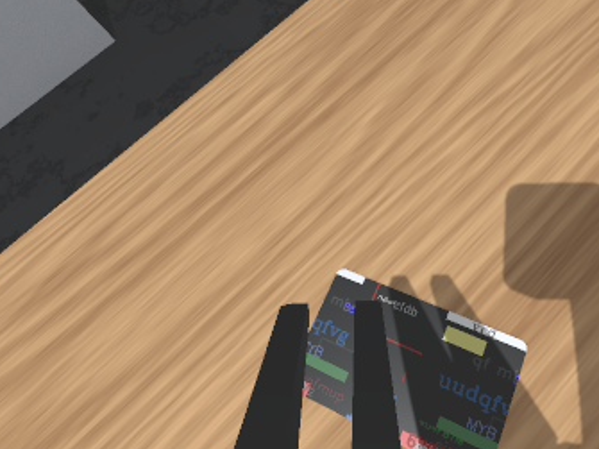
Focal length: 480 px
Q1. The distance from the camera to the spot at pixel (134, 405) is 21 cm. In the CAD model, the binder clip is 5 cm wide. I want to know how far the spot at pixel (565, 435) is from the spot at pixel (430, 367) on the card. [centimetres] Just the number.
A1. 5

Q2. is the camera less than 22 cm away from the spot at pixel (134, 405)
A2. Yes.

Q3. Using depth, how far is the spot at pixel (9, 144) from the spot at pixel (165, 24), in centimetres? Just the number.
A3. 47

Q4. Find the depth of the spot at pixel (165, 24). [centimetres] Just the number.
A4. 128

